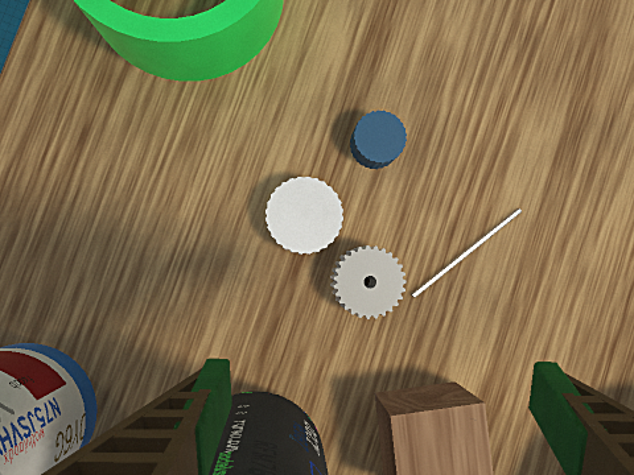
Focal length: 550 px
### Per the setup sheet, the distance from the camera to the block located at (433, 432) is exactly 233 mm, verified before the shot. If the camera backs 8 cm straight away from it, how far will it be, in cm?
31.3

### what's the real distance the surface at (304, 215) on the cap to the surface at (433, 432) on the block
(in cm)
11.3

